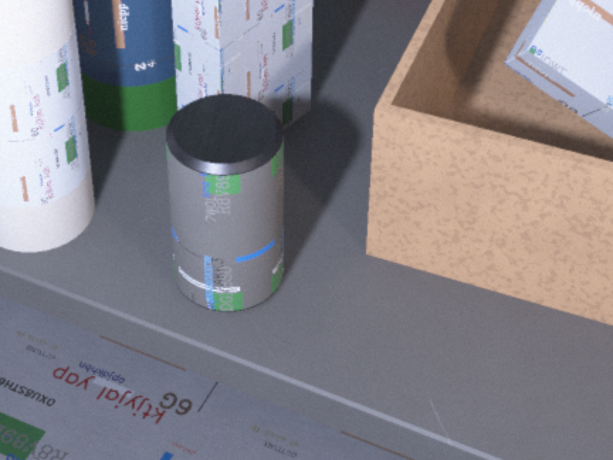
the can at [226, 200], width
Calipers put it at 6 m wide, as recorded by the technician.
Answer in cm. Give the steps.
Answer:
6 m can't be right, so I'll go by the picture.
Depth ~ 91.4 cm
Opposite edges: (170, 203), (283, 203)
Size in pixels = 283 - 170 = 113 px
Focal length ~ 1610 px
Actual size = depth * size in pixels / focal length = 91.4 * 113 / 1610 = 6.4 cm
